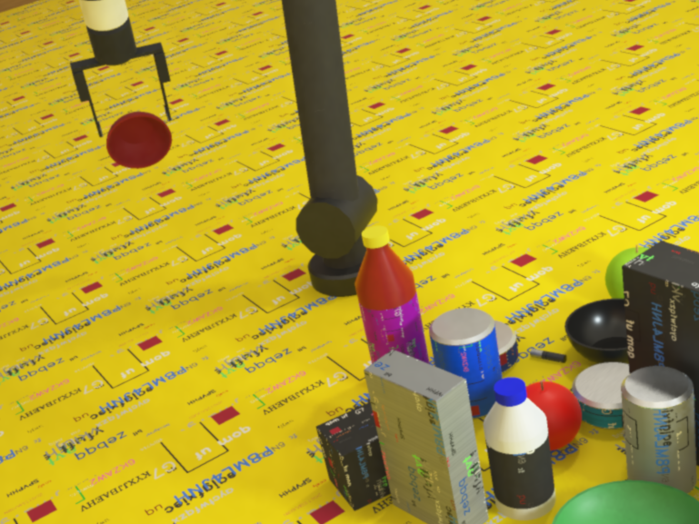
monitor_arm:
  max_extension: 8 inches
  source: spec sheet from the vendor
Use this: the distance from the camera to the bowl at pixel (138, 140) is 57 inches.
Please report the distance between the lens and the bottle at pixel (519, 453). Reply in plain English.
36.1 inches.
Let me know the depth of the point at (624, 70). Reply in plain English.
It's 75 inches away.
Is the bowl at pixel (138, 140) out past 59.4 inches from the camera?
nope
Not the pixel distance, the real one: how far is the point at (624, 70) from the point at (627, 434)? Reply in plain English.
Straight line: 44.3 inches.
